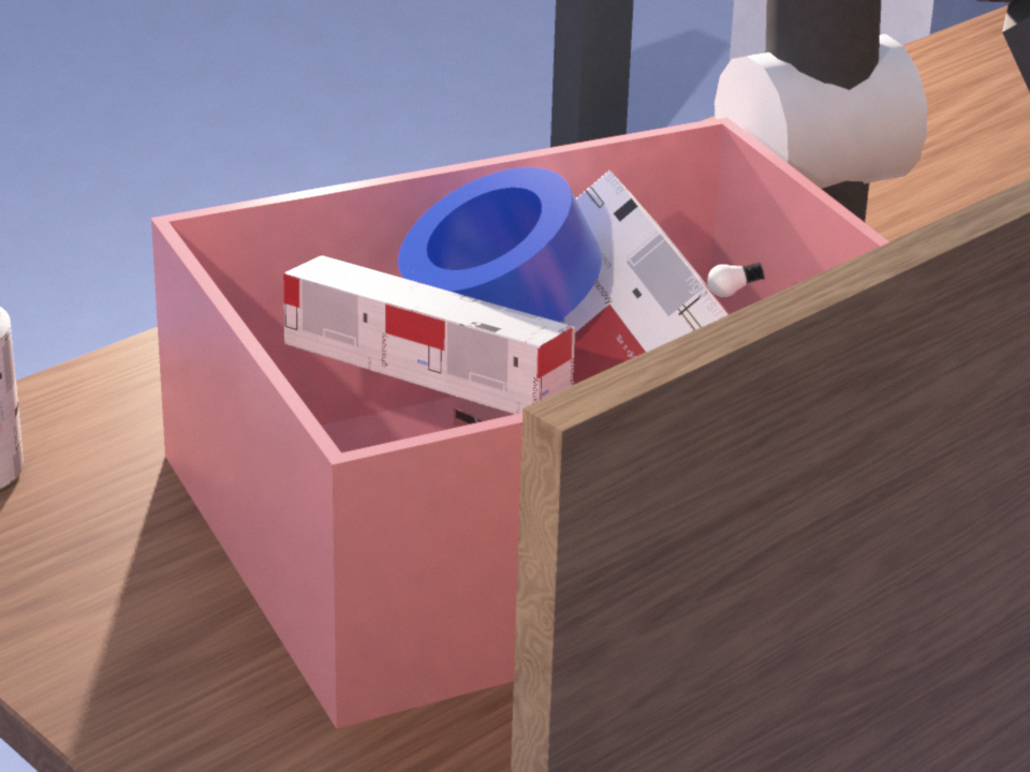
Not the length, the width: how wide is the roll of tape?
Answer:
~0.4 feet
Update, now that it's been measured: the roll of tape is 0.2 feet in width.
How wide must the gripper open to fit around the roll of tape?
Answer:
0.2 feet
